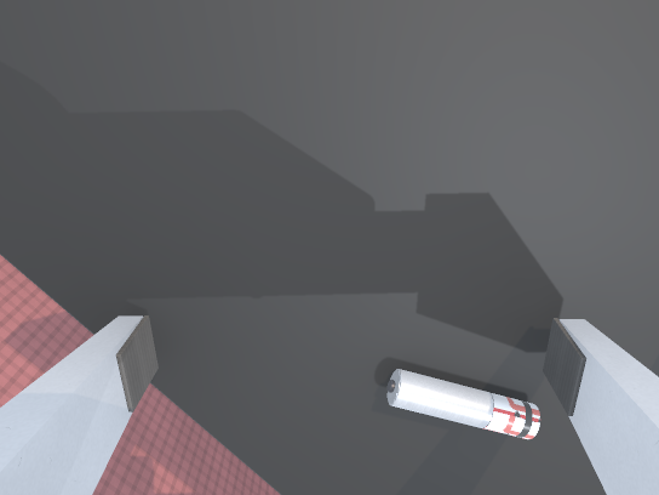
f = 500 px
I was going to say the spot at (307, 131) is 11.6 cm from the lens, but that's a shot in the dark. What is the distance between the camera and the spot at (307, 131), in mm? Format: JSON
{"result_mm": 118}
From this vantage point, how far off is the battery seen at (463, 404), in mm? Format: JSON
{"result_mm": 139}
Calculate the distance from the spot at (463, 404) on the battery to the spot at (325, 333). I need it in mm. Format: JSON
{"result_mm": 44}
